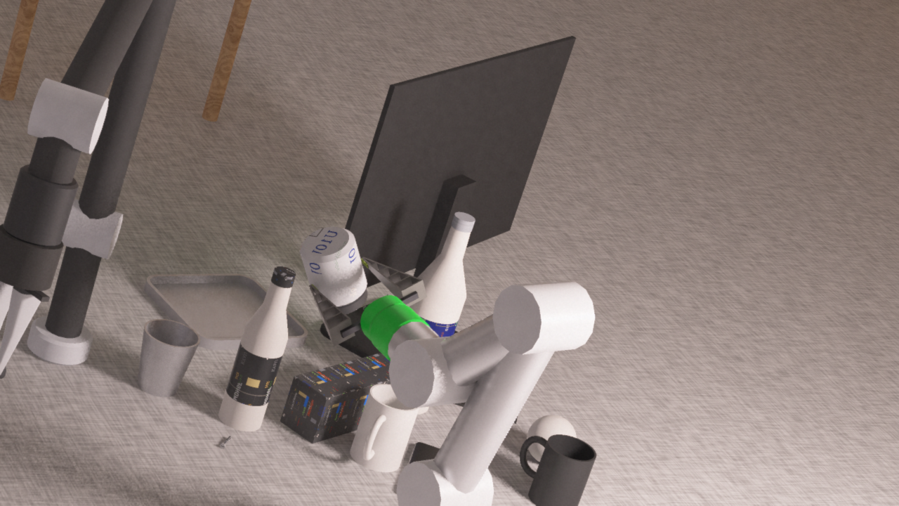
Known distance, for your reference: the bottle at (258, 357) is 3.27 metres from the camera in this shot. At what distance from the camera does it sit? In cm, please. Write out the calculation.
Depth = 327.0 cm (your figure)
Answer: 327.0 cm
